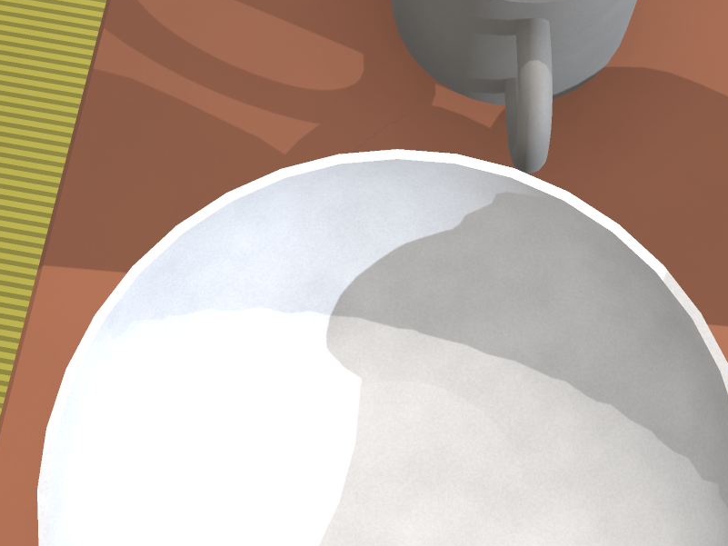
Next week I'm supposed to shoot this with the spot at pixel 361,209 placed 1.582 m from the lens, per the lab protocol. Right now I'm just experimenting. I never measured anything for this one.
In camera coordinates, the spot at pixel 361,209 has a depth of 0.427 m.
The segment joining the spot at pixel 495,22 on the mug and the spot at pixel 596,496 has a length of 0.144 m.
